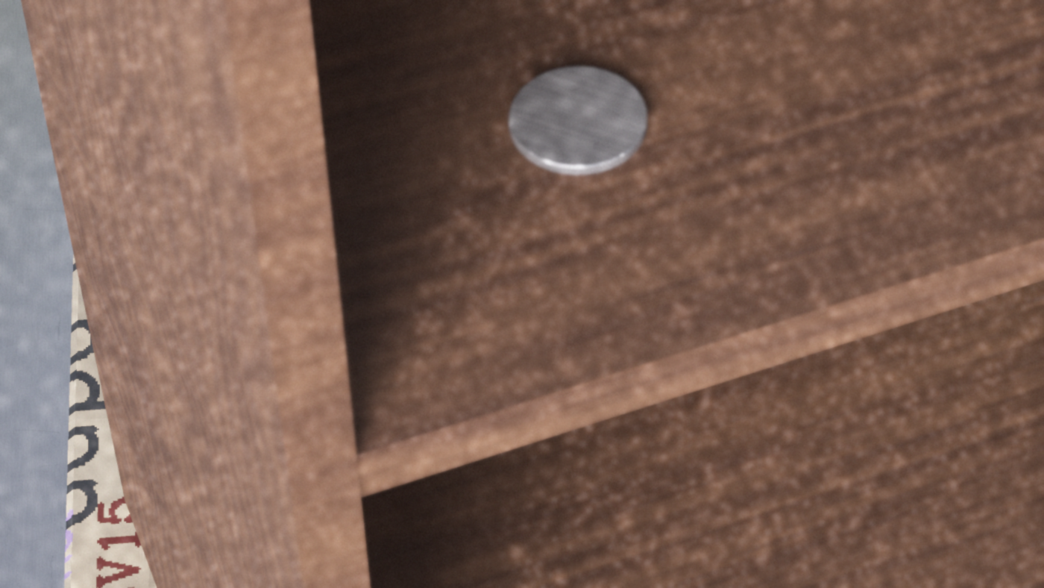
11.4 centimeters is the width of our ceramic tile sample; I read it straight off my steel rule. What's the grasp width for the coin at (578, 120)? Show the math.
Depth ≈ 49.9 cm
Endpoints: (509, 120), (646, 120)
Size in pixels = 646 - 509 = 137 px
Focal length ≈ 3000 px
Physical size = depth · size in pixels / focal length = 49.9 · 137 / 3000 = 2.3 cm
